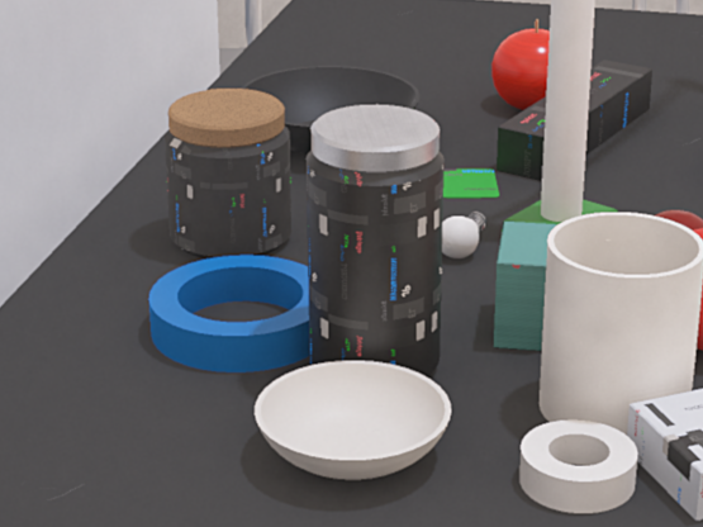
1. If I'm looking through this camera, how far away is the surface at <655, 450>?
The camera is 852 millimeters from the surface at <655, 450>.
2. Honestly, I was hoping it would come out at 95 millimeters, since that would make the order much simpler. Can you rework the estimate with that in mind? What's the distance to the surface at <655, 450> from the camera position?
Depth: 852 millimeters.
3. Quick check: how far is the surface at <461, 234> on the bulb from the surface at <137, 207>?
Approximately 245 millimeters.
